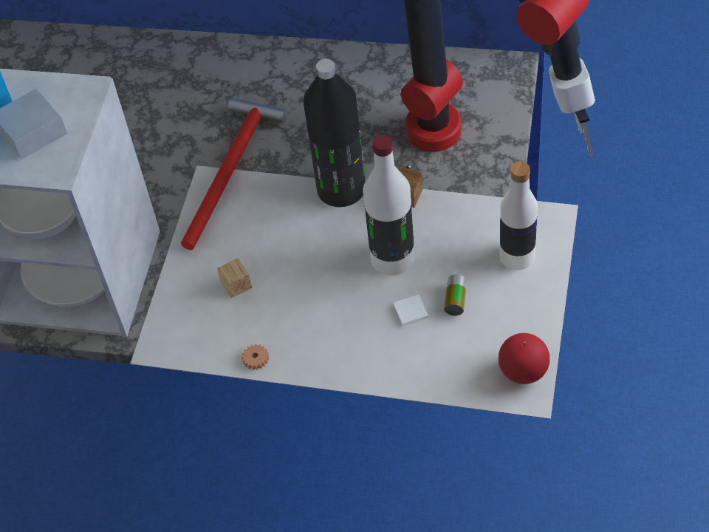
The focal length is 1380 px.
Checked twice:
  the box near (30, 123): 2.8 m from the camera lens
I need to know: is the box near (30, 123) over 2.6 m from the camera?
Yes.

